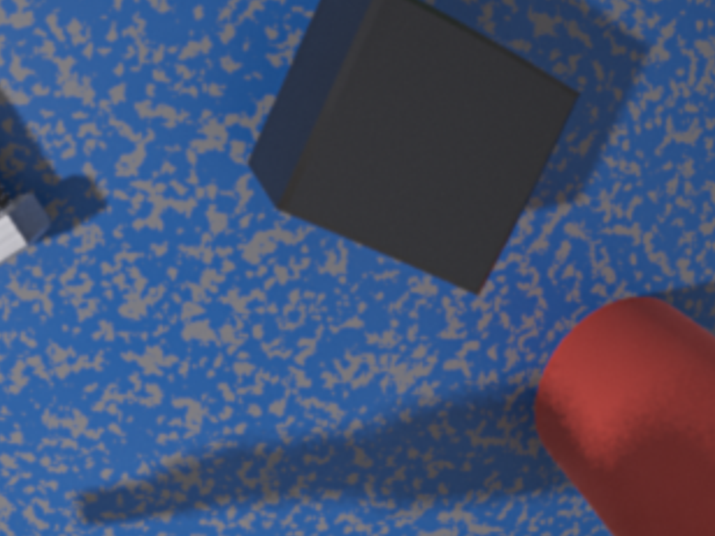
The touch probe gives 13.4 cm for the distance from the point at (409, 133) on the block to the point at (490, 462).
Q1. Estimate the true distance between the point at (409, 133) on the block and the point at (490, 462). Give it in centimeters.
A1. It comes to 13.4 cm.

